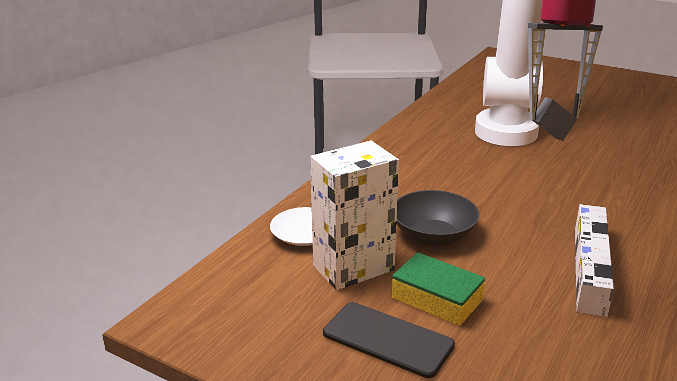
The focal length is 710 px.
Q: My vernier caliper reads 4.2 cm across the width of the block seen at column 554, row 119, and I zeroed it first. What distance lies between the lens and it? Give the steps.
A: Actual size = 4.2 cm, as given
Opposite edges: (545, 130), (563, 107)
Size in pixels = sqrt((563 - 545)^2 + (130 - 107)^2) = 29 px
Distance = focal length * actual size / size in pixels = 710 * 4.2 / 29 = 102.8 cm
